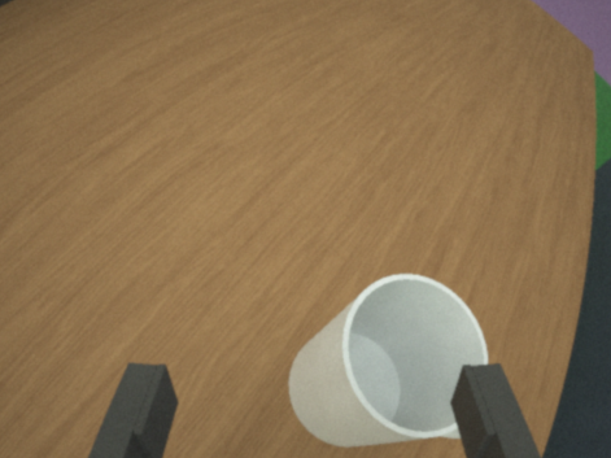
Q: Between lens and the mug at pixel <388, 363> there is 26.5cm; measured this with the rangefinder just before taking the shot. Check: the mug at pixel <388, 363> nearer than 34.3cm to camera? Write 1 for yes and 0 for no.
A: 1
